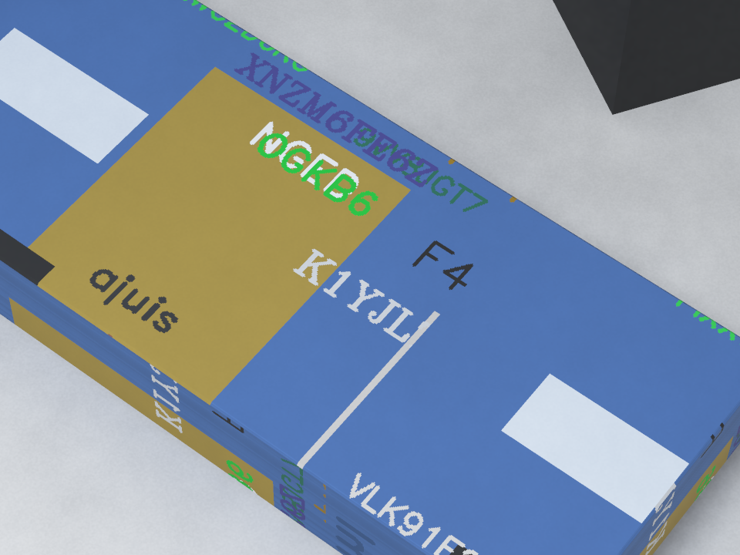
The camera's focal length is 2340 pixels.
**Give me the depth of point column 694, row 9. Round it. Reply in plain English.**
0.69 meters.

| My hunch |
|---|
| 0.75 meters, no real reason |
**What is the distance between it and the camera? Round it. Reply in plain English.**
I'd say 0.69 meters.

